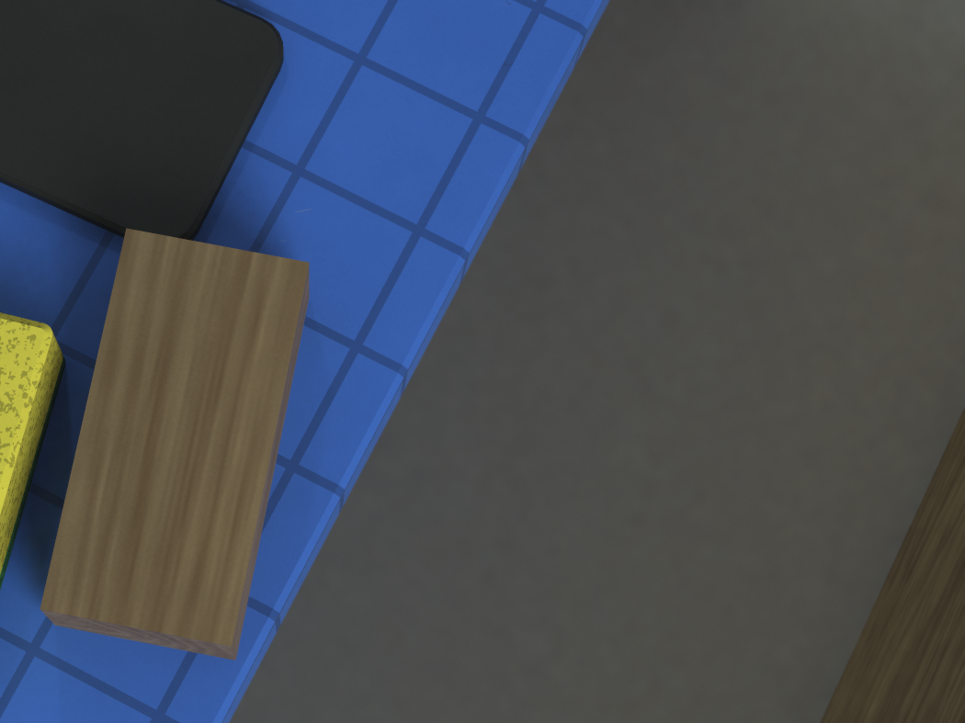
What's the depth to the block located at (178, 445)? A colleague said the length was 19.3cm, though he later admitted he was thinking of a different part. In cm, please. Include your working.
True size ~ 10.8 cm
Edge pixels: (136, 640), (216, 245)
Size in pixels = sqrt((216 - 136)**2 + (640 - 245)**2) = 403 px
Focal length ~ 2100 px
Depth = focal length * true size / size in pixels = 2100 * 10.8 / 403 = 56.3 cm
